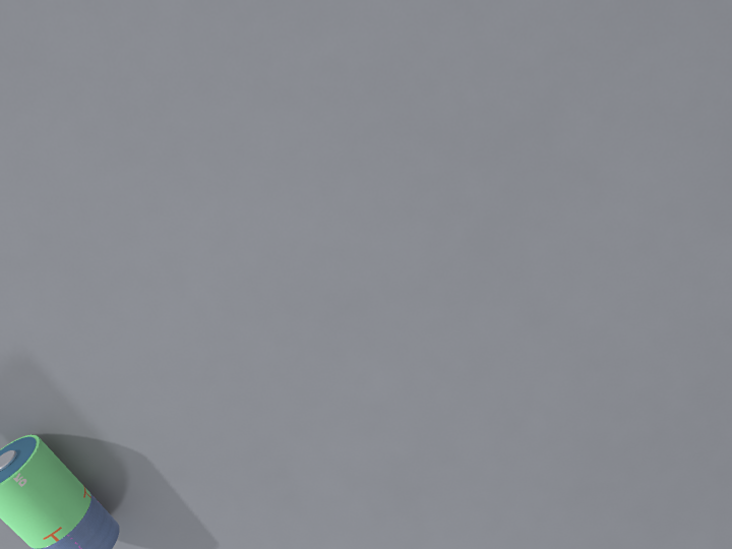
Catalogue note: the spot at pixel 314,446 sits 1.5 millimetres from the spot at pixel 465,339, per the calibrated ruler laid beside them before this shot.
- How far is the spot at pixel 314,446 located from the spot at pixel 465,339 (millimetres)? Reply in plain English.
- 1.5 millimetres can't be right. It looks like about 72 millimetres.
